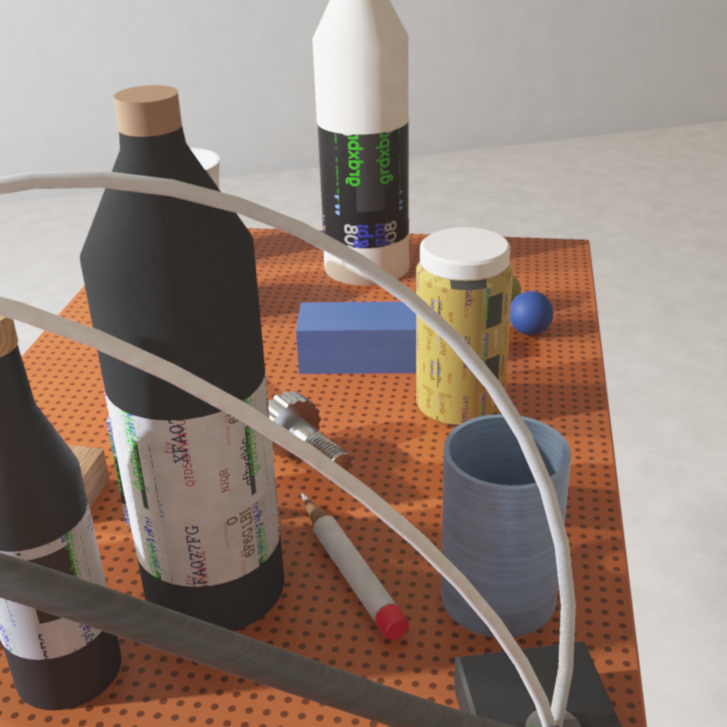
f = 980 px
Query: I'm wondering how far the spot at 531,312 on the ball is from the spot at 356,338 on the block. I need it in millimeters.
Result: Looks like 161 mm.
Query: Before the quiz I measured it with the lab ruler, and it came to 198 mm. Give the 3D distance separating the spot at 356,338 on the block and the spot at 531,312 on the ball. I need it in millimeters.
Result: 198 mm
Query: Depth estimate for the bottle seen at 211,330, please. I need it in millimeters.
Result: 595 mm.
